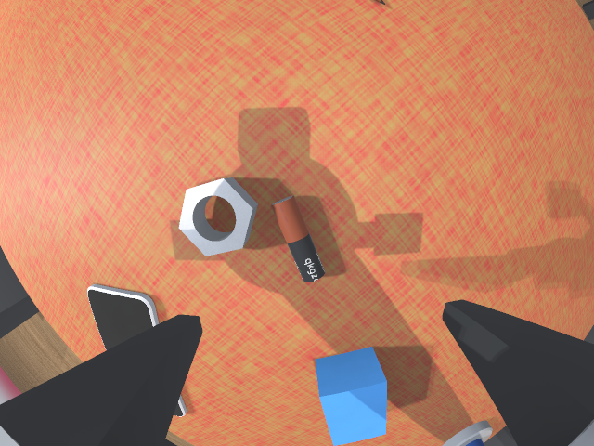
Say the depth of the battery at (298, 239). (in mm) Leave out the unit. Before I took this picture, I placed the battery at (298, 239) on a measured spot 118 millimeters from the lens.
118
